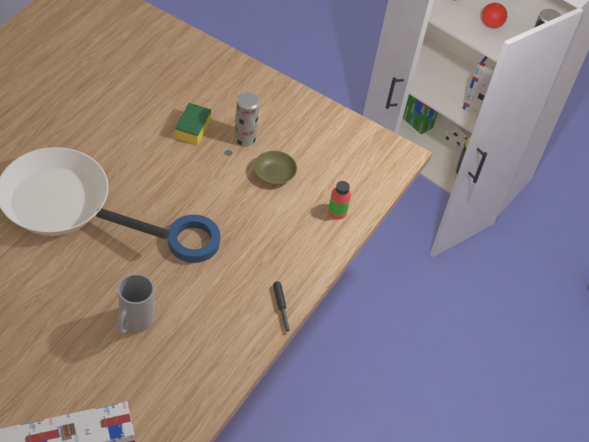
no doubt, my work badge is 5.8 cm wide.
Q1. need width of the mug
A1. 7 cm.

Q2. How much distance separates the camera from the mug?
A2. 203 cm.

